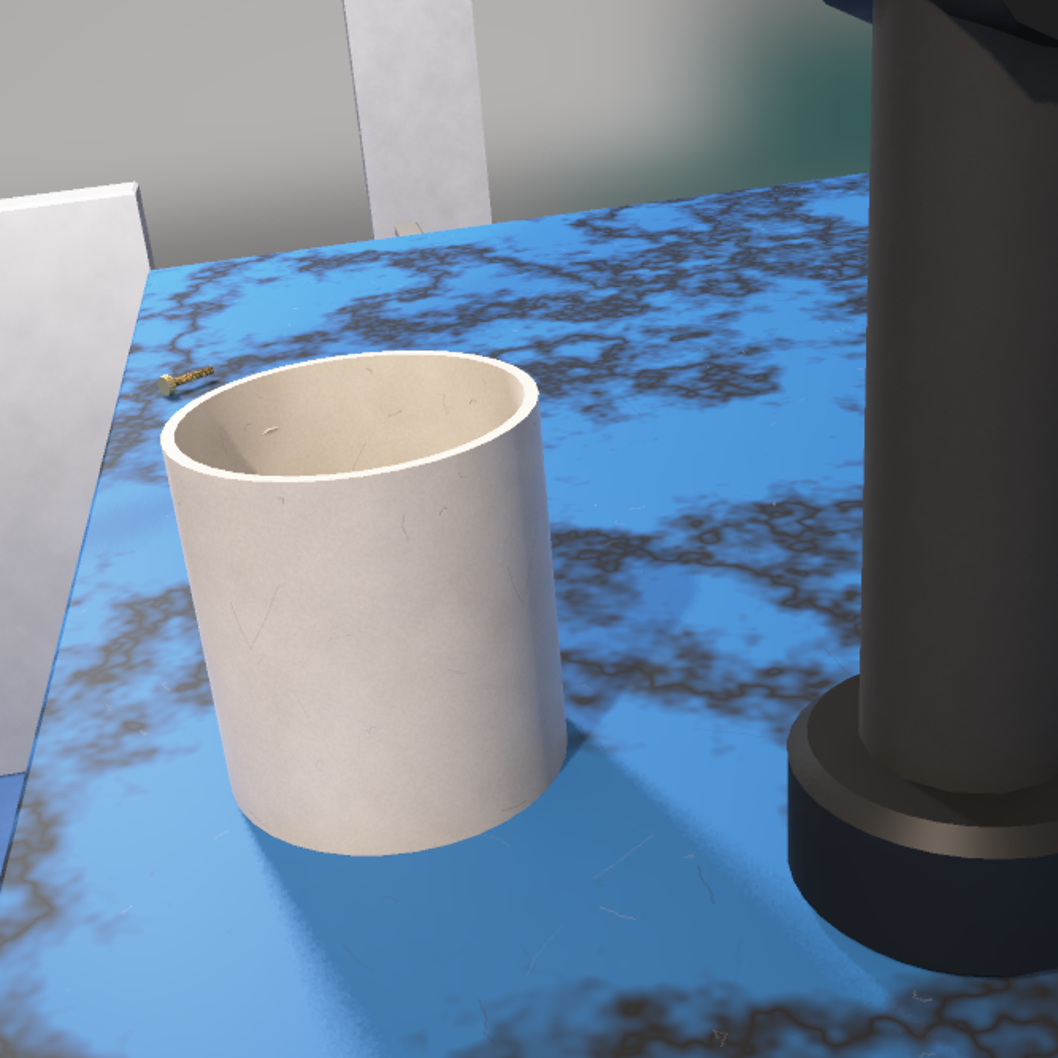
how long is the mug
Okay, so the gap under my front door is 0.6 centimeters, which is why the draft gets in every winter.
12.6 centimeters.
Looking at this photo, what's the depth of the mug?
29.7 centimeters.
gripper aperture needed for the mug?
8.2 centimeters.
